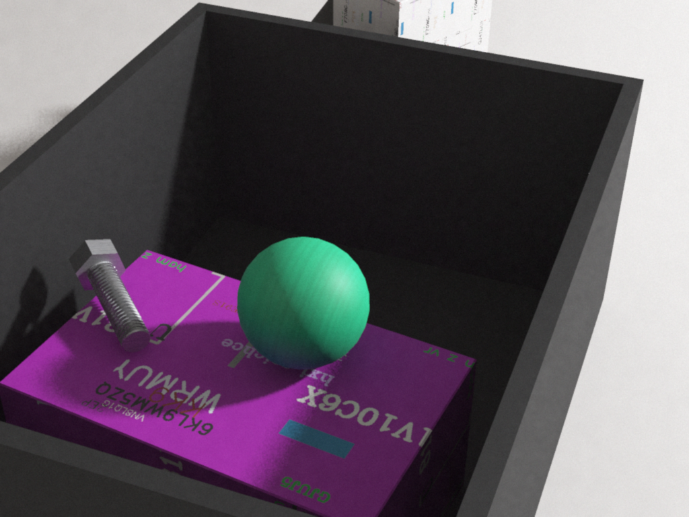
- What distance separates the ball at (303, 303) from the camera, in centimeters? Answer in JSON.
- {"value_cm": 54.7}
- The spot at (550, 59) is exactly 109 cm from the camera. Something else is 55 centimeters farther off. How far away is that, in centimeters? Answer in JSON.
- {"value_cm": 164}
